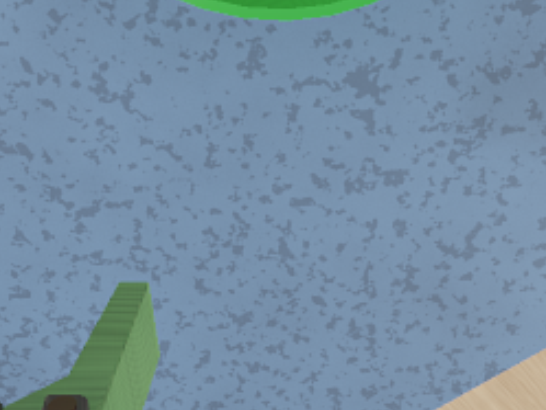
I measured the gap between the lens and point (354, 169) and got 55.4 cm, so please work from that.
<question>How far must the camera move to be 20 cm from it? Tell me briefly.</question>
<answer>That comes to 35.4 cm.</answer>
